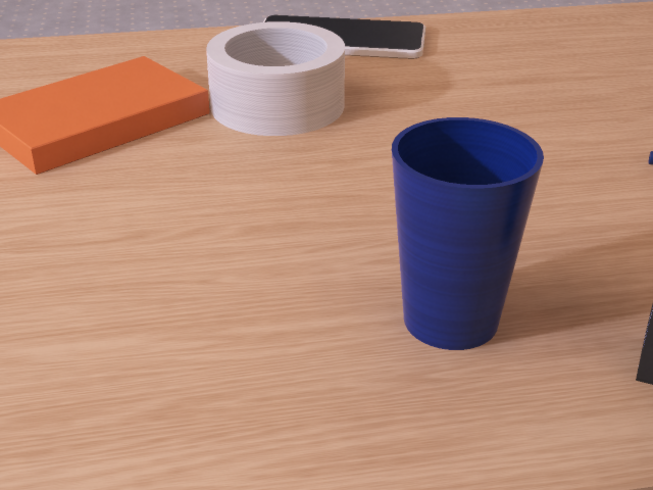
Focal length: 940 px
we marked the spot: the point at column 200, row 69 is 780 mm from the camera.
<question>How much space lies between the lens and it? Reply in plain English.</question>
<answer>It's 780 mm away.</answer>
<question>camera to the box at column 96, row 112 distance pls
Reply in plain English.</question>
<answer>665 mm.</answer>
